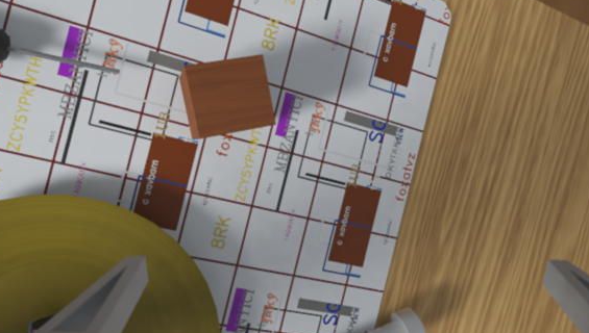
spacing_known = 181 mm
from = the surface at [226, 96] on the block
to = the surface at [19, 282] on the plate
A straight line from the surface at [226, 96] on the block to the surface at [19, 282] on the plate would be 181 mm long.
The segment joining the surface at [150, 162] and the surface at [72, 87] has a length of 69 mm.
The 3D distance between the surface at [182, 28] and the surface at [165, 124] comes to 68 mm.
